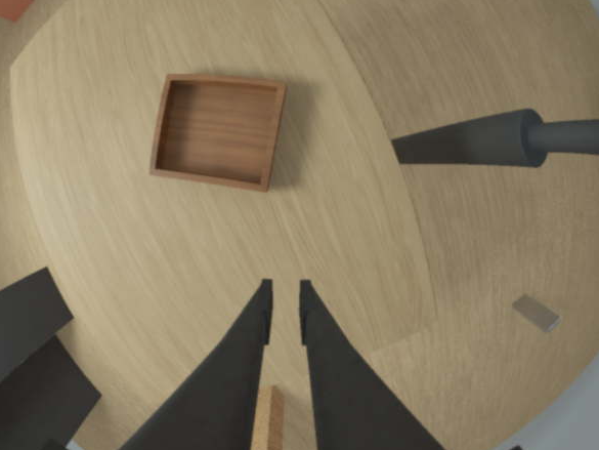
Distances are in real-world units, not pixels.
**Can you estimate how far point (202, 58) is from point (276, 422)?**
1438 mm

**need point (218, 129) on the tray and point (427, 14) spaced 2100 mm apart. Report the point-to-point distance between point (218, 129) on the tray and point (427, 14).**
1344 mm

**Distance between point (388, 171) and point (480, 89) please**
1239 mm

